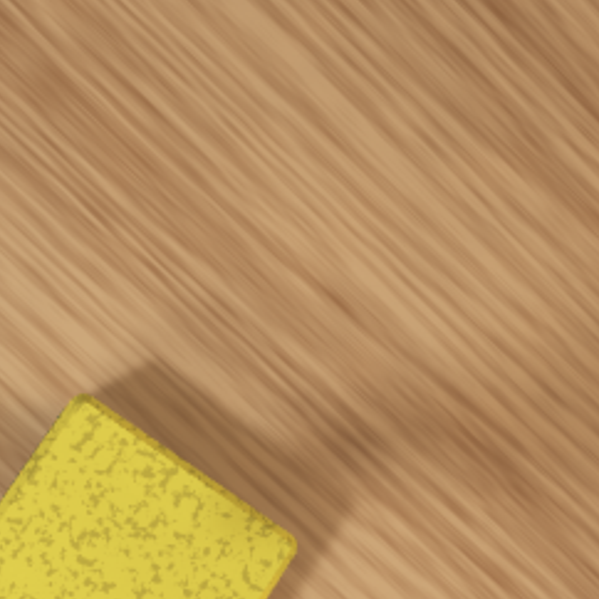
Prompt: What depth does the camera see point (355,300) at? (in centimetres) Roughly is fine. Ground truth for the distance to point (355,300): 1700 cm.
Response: Roughly 27 cm. The 1700 cm figure must have the wrong number or unit.

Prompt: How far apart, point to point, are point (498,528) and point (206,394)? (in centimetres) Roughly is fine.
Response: approx 8 cm

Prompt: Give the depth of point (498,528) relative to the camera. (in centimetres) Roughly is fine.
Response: 27 cm from the camera.

